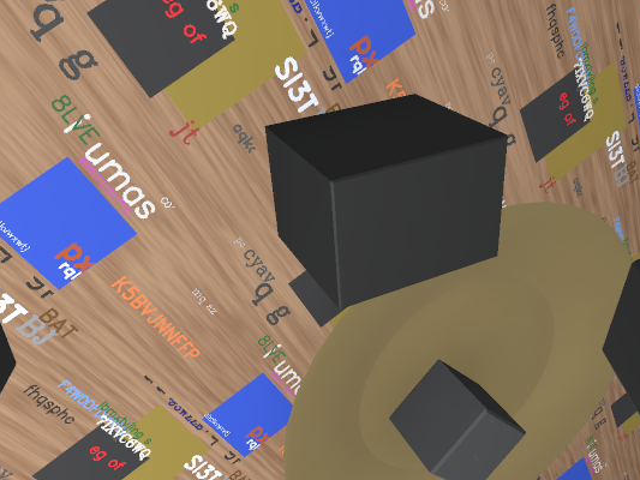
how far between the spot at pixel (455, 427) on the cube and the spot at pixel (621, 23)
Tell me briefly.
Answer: Just about 23.7cm.
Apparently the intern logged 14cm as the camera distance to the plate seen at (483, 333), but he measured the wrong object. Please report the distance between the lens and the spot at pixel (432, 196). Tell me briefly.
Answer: Estimated at 22.7cm.
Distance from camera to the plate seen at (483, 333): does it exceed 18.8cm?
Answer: yes
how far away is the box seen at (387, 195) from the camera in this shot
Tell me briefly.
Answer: 21.8cm from the camera.
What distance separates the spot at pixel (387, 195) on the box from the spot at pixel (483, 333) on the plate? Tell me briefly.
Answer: About 19.3cm apart.
